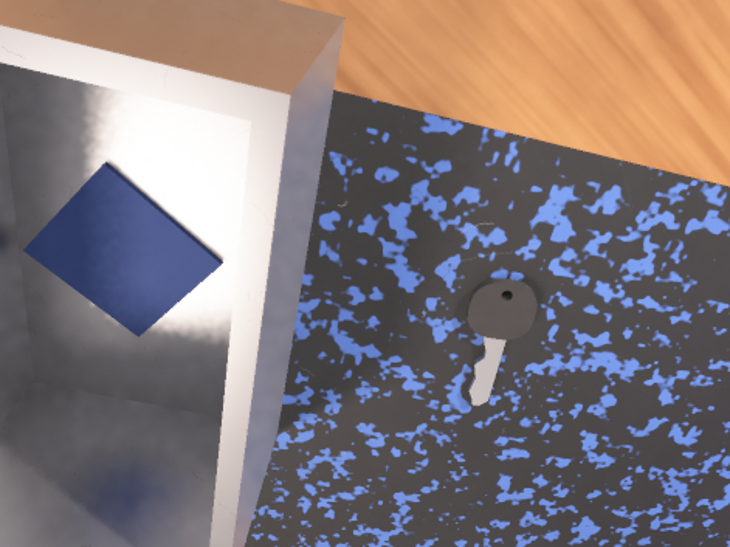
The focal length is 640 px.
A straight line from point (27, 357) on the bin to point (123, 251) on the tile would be 65 millimetres long.
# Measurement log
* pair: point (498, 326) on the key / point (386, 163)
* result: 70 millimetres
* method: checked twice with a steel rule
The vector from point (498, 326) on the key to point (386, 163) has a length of 70 millimetres.
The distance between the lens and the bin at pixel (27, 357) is 245 millimetres.
